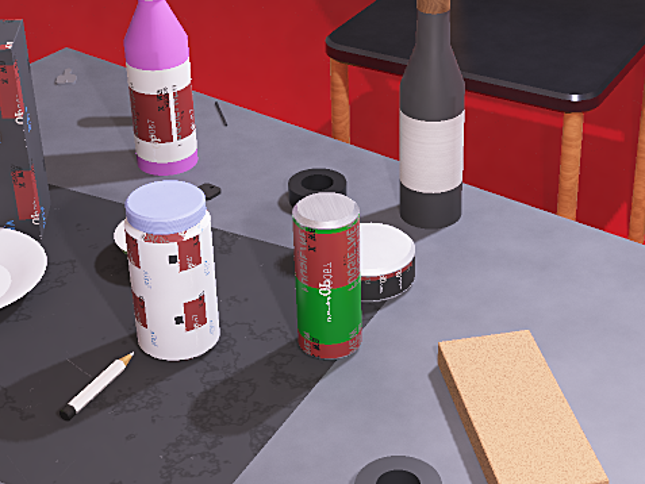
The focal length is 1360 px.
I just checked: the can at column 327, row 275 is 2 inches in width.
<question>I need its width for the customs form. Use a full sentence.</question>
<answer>Edge to edge, the can at column 327, row 275 spans 2 inches.</answer>
